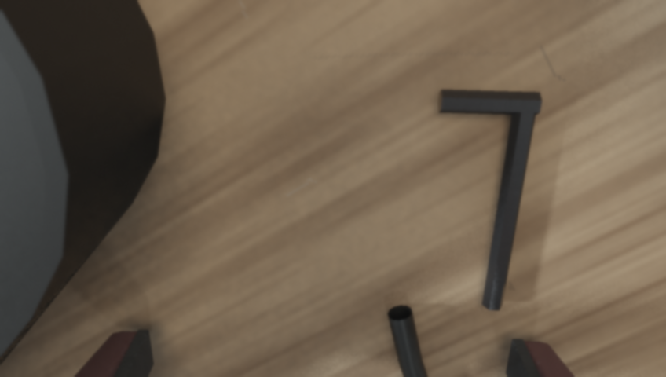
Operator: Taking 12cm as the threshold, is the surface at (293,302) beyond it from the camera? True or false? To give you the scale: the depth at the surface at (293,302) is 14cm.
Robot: True
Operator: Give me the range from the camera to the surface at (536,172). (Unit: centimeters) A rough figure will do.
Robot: 12cm
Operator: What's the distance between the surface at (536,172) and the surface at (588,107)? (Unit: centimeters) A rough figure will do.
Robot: 2cm
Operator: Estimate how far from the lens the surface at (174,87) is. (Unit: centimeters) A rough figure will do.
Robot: 12cm
